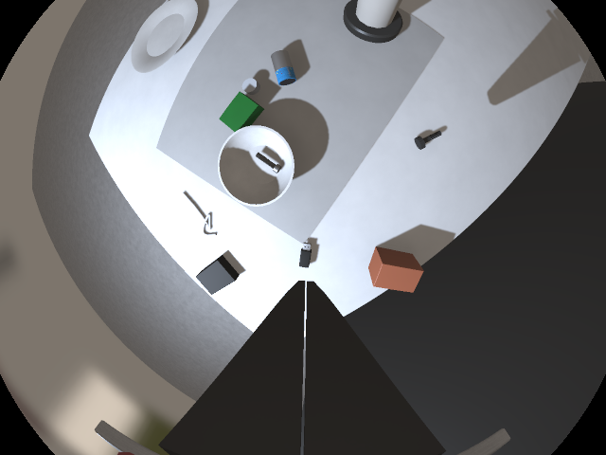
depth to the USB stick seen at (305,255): 33.6 cm.
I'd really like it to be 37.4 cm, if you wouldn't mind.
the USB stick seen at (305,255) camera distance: 33.6 cm.
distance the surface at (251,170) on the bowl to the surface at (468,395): 49 cm.
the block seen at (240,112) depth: 25.3 cm.
